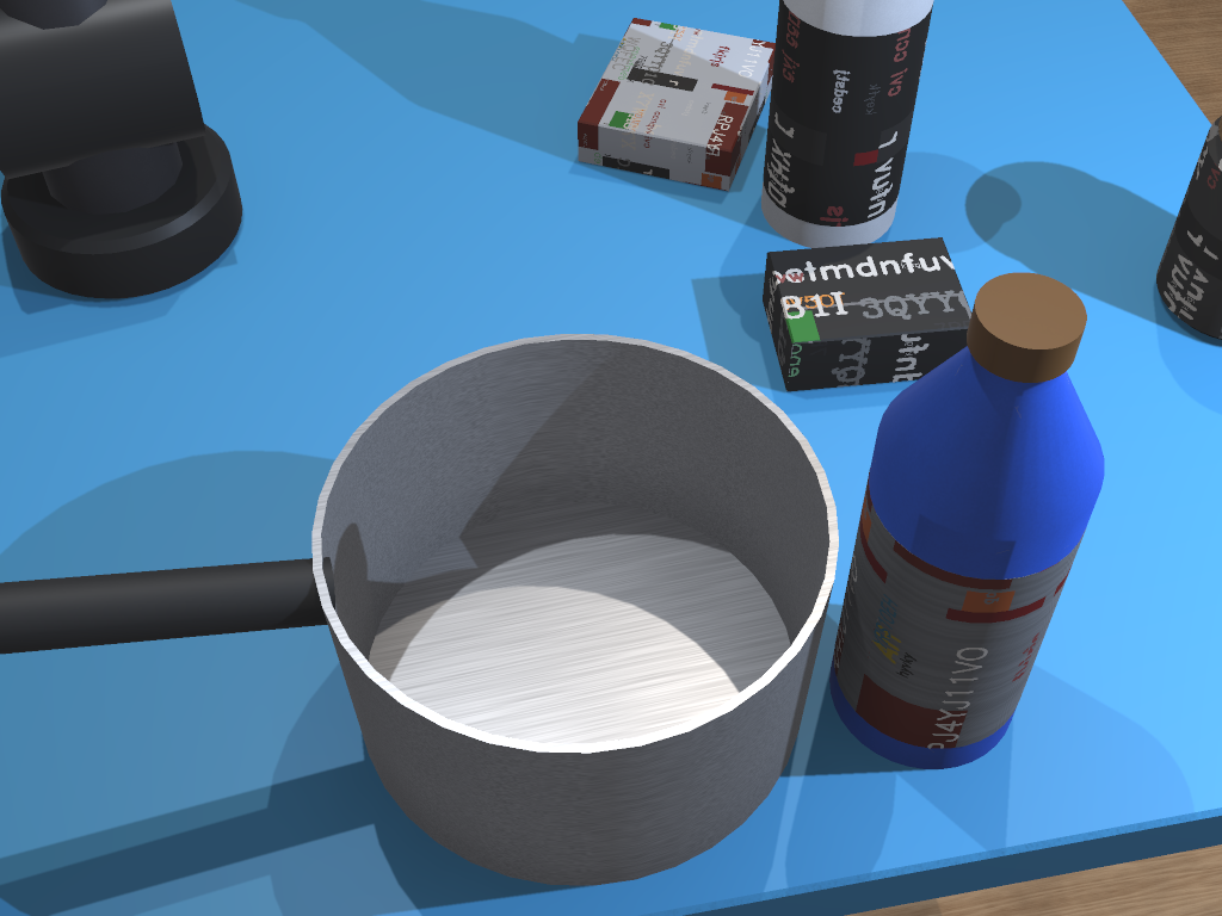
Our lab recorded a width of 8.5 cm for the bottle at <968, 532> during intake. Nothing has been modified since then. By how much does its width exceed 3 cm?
5.5 cm.
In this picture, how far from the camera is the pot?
~75.6 cm.
